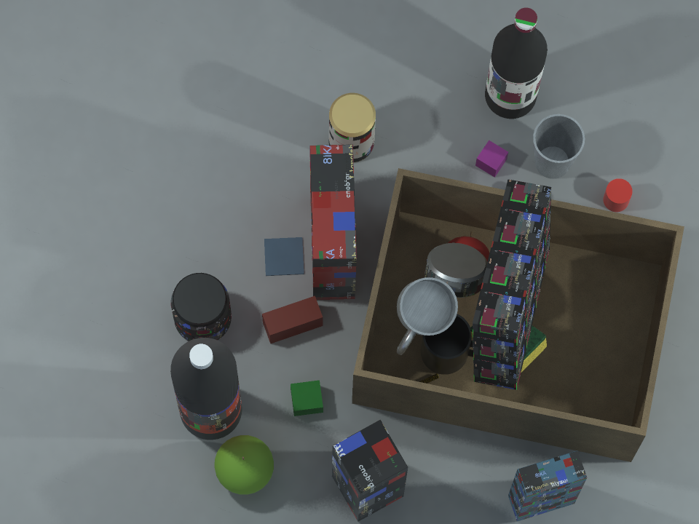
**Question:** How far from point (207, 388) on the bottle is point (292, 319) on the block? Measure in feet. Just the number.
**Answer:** 1

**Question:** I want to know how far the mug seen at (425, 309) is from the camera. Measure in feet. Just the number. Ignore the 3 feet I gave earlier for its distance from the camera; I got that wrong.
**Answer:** 12

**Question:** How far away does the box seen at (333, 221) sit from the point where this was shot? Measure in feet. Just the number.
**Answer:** 12

